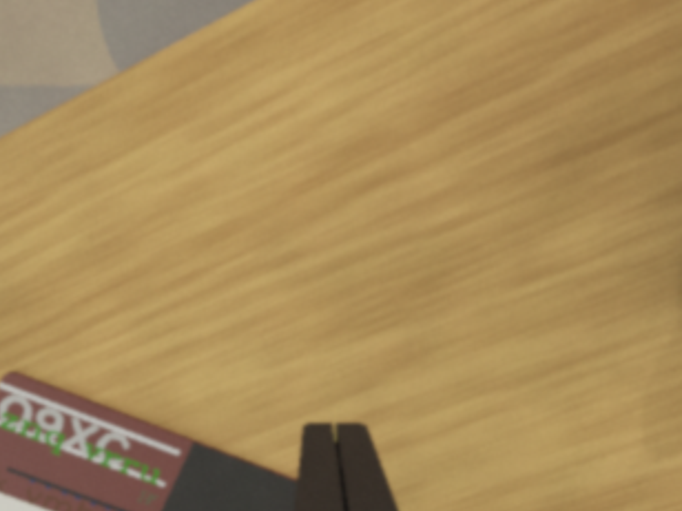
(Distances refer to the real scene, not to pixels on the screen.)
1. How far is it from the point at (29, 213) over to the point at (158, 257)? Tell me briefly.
Close to 1.1in.
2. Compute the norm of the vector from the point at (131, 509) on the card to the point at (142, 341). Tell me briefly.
That's roughly 1.8in.
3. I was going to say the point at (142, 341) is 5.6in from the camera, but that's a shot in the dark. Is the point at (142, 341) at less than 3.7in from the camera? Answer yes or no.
No.
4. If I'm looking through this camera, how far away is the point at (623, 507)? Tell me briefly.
Somewhere near 6.2in.
